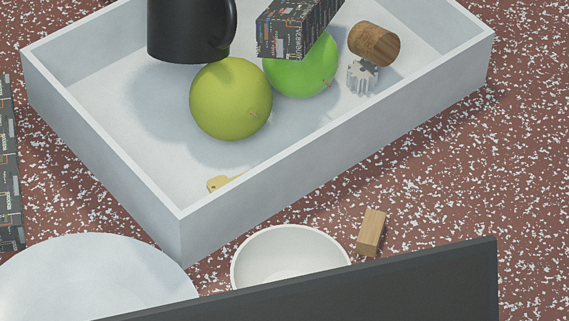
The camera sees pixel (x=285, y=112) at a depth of 131.4 cm.
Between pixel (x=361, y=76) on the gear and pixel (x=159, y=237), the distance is 27.5 cm.
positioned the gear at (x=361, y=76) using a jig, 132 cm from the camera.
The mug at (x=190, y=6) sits 121.2 cm from the camera.
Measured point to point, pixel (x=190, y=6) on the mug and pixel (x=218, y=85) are 7.8 cm apart.
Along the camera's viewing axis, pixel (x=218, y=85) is 123.1 cm out.
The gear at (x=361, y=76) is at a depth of 132 cm.
